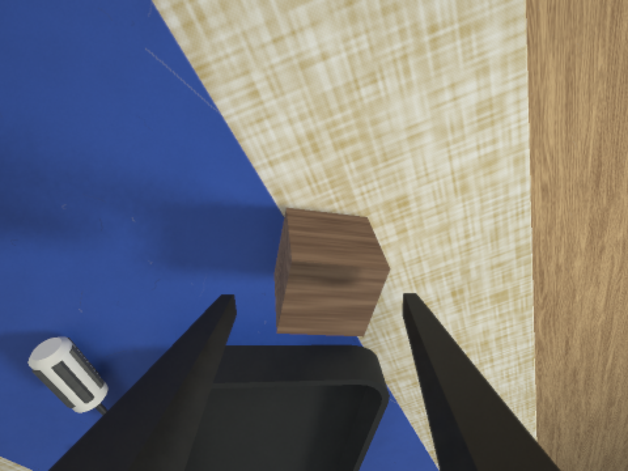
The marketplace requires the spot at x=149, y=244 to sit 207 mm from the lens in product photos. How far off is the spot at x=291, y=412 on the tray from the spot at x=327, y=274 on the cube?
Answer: Going straight from the spot at x=327, y=274 on the cube to the spot at x=291, y=412 on the tray covers 185 mm.
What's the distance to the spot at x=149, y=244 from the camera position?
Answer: The camera is separated from the spot at x=149, y=244 by 200 mm.
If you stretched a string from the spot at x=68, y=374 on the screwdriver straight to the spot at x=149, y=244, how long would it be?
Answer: The 3D distance between the spot at x=68, y=374 on the screwdriver and the spot at x=149, y=244 comes to 94 mm.
